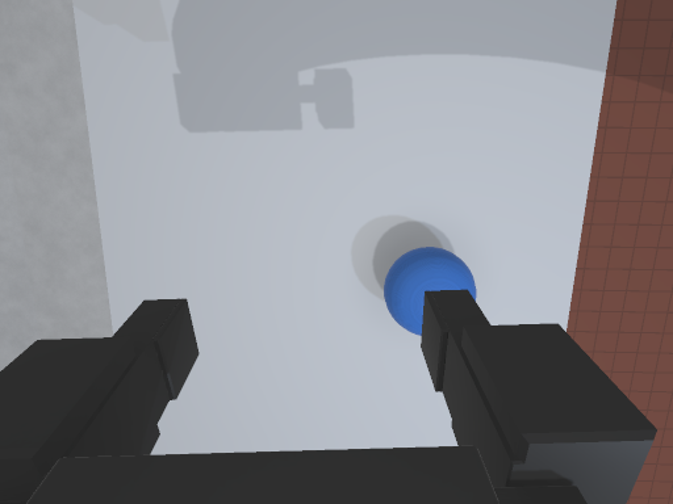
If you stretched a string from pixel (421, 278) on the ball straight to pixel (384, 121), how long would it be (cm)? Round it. 13
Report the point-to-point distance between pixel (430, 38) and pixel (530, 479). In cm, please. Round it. 29
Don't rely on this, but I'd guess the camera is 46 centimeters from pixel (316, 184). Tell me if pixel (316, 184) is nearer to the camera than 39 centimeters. yes
